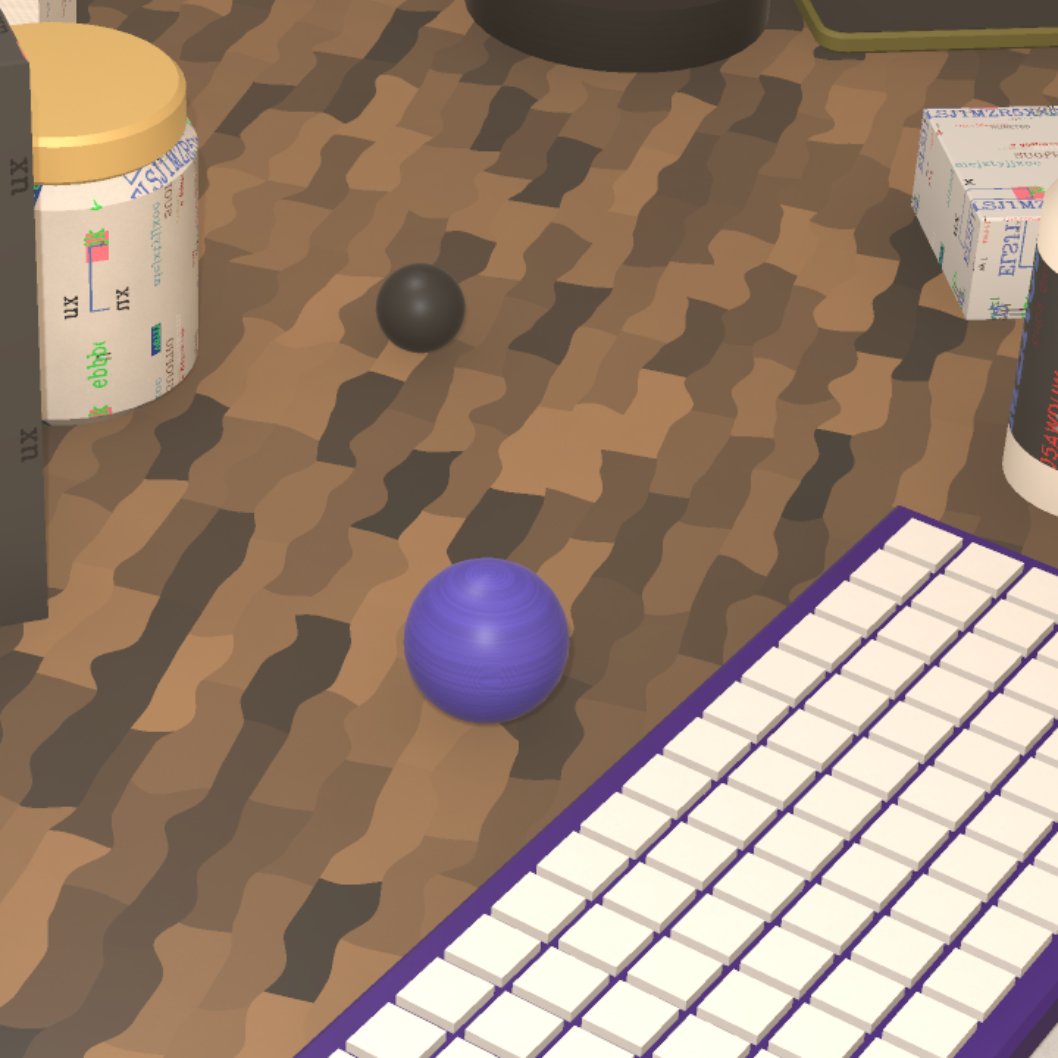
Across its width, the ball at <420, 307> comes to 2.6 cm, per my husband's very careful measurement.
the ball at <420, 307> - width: 2.6 cm.
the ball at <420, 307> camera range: 100.2 cm.
